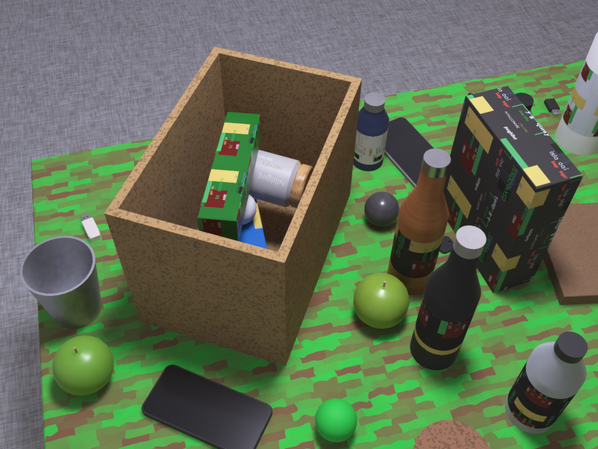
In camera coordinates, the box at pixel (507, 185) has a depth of 32 in.
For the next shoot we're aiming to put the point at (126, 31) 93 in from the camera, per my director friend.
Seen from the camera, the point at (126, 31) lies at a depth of 93.5 in.
